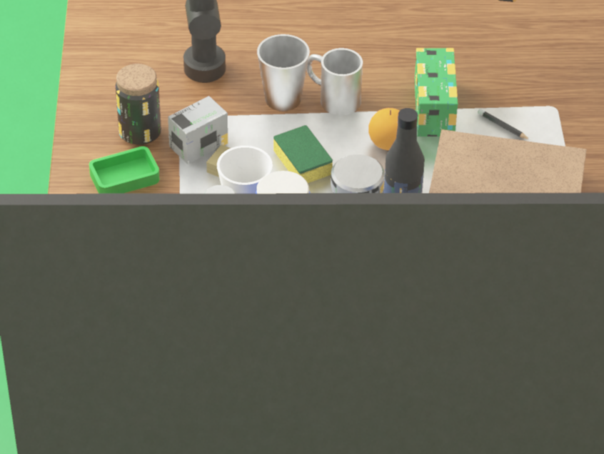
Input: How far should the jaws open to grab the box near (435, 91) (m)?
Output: Somewhere near 0.07m.
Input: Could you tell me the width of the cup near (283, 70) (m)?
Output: Around 0.07m, I'd say.
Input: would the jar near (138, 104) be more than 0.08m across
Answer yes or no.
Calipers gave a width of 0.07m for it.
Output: No.
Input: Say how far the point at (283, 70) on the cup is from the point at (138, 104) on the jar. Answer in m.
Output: It comes to 0.25m.
